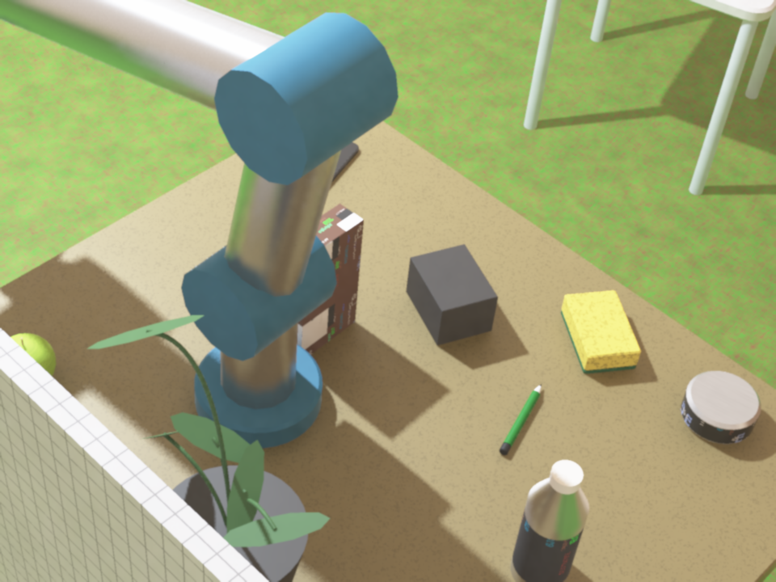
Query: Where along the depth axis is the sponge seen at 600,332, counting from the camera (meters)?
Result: 1.59
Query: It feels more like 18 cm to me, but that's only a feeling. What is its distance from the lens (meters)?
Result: 1.59
